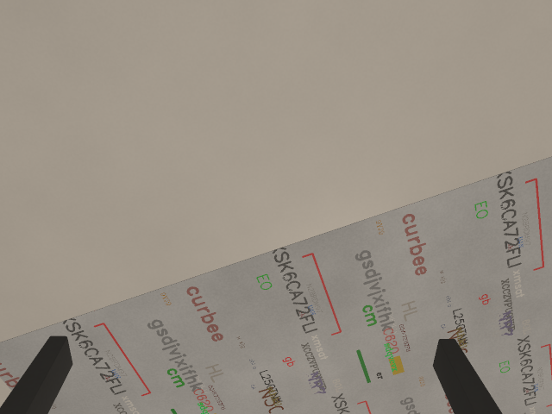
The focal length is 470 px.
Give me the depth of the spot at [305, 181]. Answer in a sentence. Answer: The spot at [305, 181] sits 163 mm from the camera.
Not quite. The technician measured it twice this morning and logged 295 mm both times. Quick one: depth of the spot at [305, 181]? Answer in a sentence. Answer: The spot at [305, 181] is at a depth of 295 mm.
